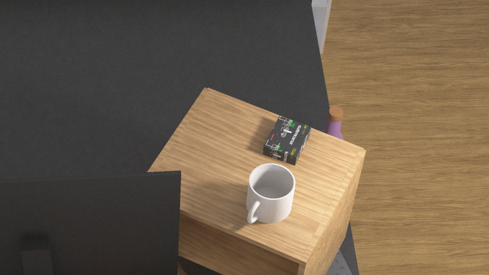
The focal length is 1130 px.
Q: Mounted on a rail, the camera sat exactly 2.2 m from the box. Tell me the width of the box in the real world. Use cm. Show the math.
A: Depth ≈ 220.0 cm (your figure)
Endpoints: (270, 134), (304, 146)
Span in the image = √((304 − 270)² + (146 − 134)²) = 36 px
Real span = depth × span in the image ÷ focal length = 220.0 × 36 ÷ 1130 = 7.0 cm
